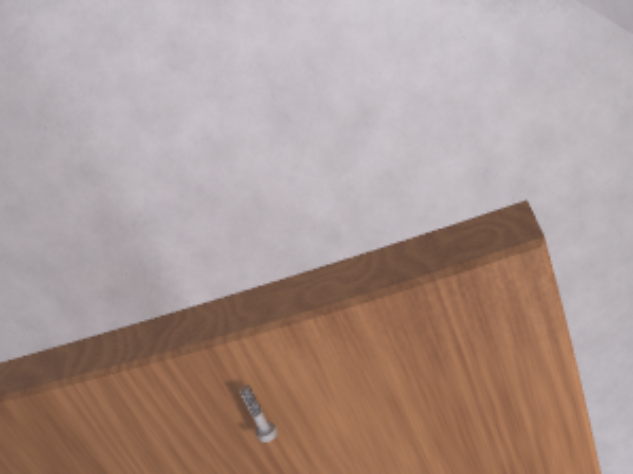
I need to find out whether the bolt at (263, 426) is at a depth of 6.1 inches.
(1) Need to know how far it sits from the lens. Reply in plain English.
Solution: It's 9.5 inches away.
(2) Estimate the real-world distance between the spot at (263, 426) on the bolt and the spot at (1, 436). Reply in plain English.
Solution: I'd say 4.5 inches.
